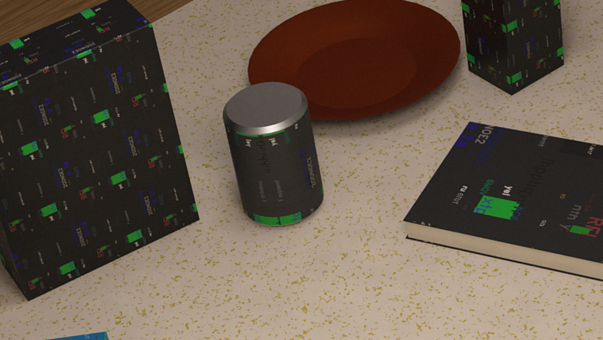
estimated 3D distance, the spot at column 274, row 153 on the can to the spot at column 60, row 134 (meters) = 0.18
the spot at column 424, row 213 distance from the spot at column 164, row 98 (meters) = 0.24
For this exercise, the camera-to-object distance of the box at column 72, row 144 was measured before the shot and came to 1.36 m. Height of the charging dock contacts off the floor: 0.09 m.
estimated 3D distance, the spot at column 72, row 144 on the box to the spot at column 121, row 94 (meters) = 0.06
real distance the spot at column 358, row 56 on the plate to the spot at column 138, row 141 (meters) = 0.32
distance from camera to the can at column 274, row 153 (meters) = 1.39
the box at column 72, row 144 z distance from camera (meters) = 1.36
